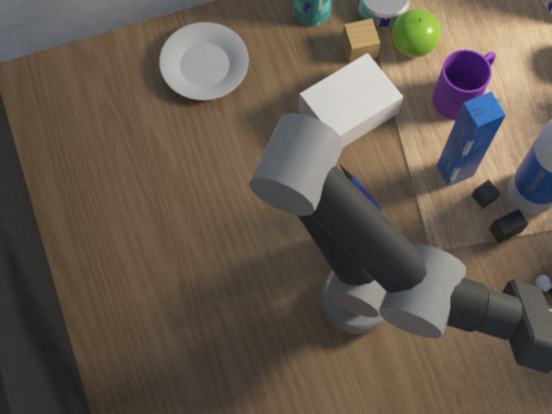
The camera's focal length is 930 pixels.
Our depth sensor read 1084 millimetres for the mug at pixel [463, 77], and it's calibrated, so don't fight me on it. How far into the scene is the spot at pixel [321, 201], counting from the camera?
Around 734 millimetres
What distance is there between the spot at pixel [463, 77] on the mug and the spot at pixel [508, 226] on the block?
Around 193 millimetres
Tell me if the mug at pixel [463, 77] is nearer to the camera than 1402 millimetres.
Yes
